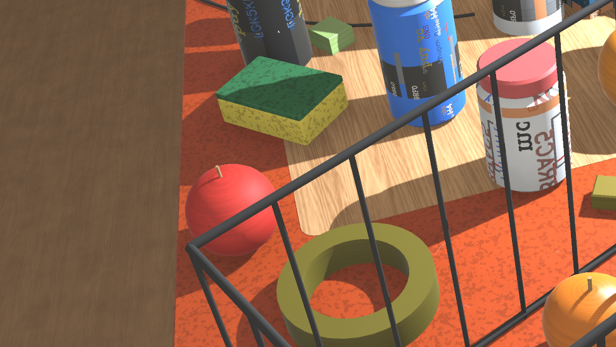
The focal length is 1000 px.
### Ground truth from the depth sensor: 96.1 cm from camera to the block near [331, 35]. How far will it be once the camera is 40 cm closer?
56.1 cm

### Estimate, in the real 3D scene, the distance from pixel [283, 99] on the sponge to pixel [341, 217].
13.8 cm

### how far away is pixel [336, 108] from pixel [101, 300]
126.3 cm

